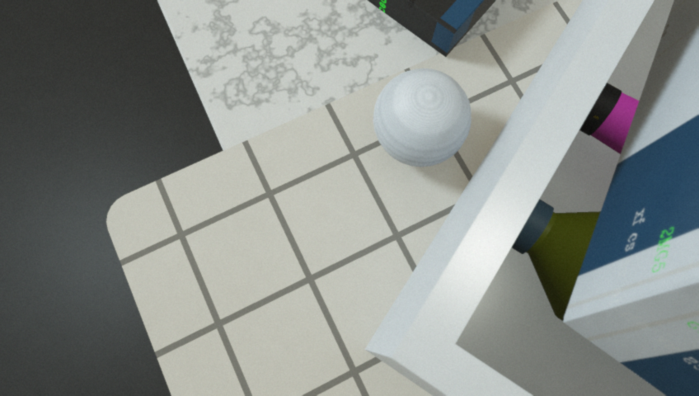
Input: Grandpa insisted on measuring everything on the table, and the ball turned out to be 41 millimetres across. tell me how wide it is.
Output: 41 millimetres
